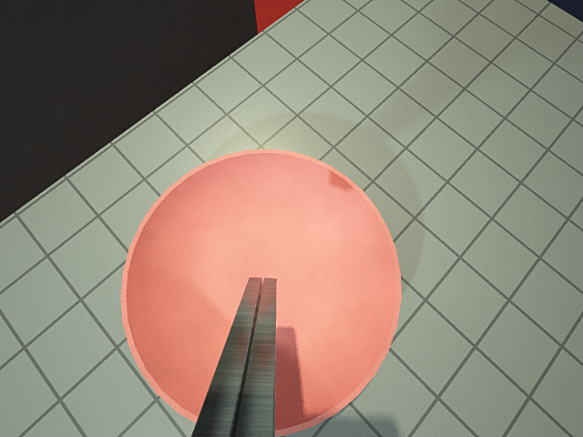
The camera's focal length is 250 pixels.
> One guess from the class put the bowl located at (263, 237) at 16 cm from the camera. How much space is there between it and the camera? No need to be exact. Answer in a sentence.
Measured from the camera, the bowl located at (263, 237) is 19 cm away.
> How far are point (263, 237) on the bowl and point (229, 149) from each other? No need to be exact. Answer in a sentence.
A straight line from point (263, 237) on the bowl to point (229, 149) would be 8 cm long.
